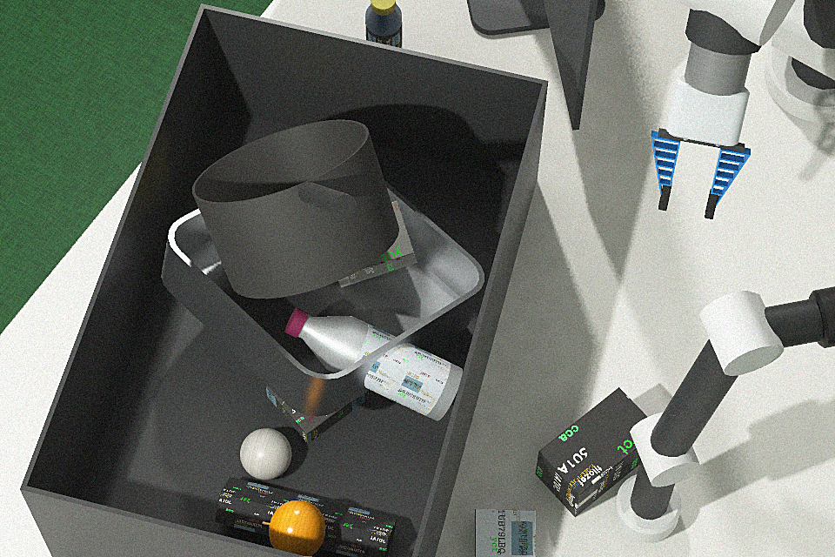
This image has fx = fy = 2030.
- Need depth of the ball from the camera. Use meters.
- 2.21 metres
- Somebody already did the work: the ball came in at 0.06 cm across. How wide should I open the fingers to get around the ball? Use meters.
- Roughly 0.06 metres. The 0.06 cm figure must have the wrong number or unit.
